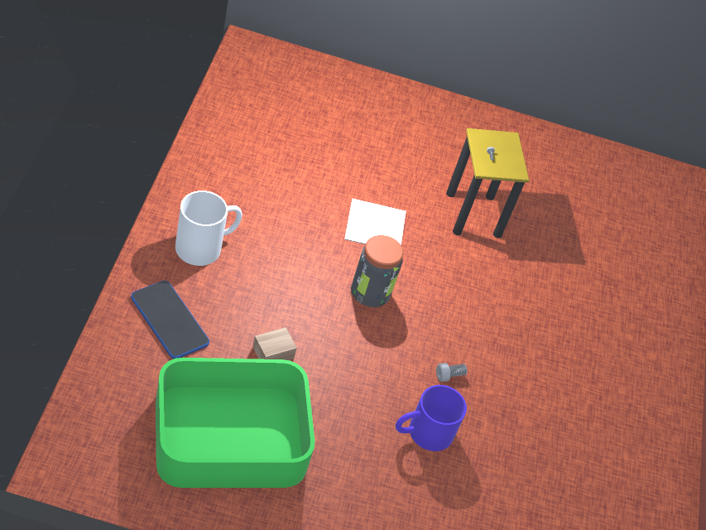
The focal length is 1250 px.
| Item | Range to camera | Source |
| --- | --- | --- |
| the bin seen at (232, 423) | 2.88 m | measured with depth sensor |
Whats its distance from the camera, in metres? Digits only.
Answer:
2.88
